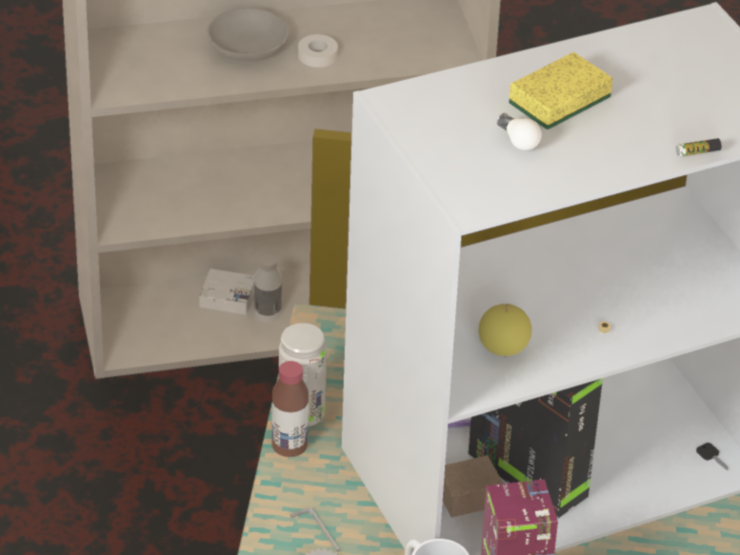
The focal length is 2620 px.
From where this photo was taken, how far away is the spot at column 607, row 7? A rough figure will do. around 5.4 metres
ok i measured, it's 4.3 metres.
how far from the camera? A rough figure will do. 4.3 metres
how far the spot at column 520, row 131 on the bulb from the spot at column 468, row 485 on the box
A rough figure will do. around 0.4 metres
